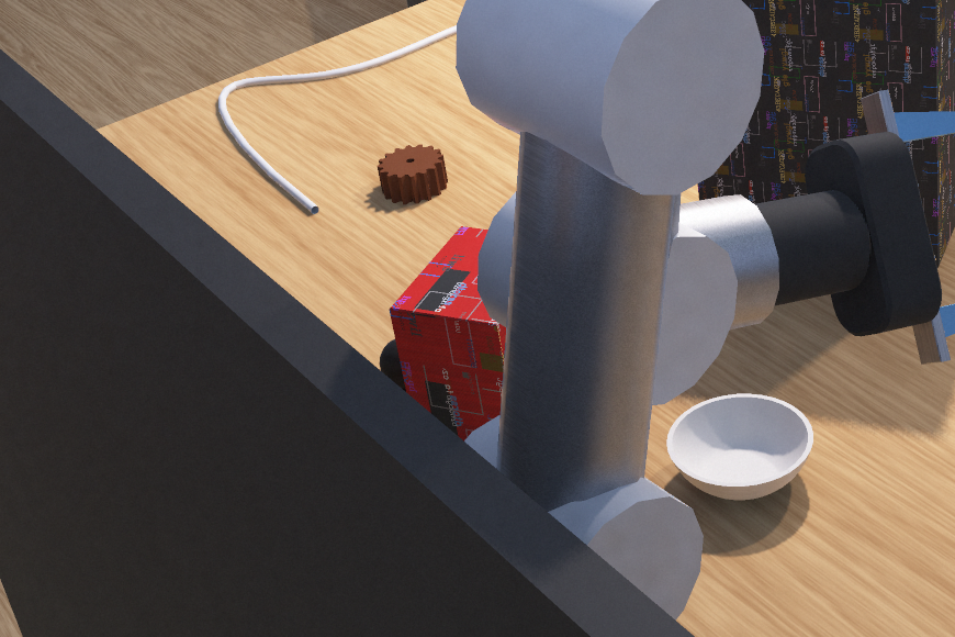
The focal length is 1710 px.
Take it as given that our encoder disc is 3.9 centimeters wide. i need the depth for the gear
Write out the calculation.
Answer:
True span ≈ 5.0 cm
Edge pixels: (380, 181), (444, 168)
Span in the image = √((444 − 380)² + (181 − 168)²) = 65 px
Depth = focal length × true span ÷ span in the image = 1710 × 5.0 ÷ 65 = 131.5 cm
